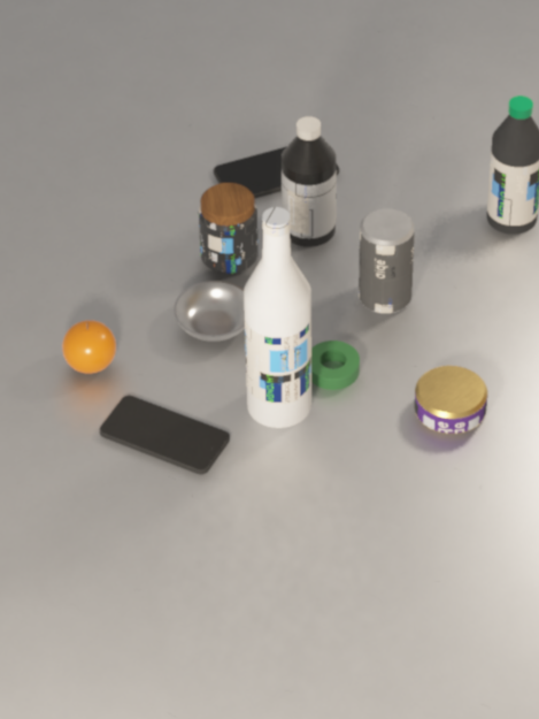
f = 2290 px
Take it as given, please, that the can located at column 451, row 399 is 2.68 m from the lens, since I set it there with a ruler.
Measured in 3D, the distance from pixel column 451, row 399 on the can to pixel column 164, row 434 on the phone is 0.34 m.
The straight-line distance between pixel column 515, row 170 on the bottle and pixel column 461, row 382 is 0.31 m.
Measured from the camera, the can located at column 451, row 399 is 2.68 m away.
